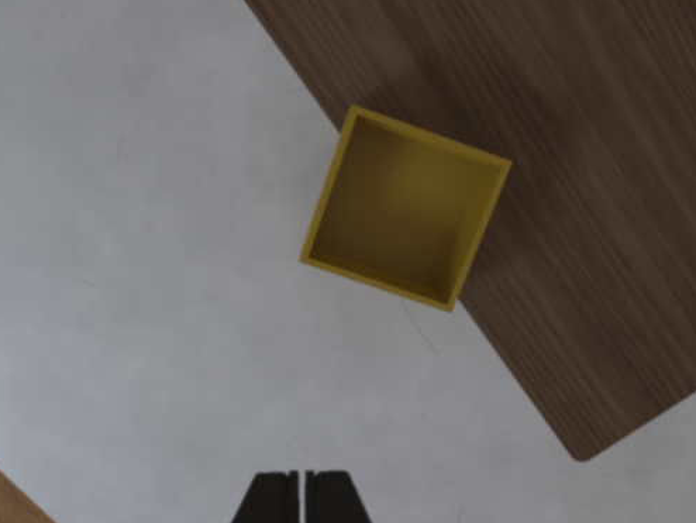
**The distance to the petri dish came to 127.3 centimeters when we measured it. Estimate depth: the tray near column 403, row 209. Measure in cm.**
40.1

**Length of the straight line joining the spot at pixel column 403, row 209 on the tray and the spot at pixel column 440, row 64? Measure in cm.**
9.2

